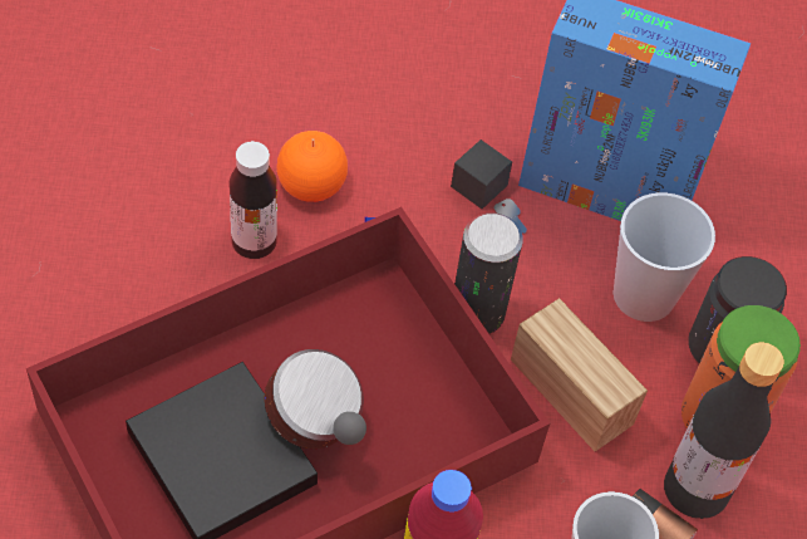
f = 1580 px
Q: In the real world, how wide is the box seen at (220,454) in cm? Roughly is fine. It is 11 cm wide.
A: Using the given value, 11 cm.
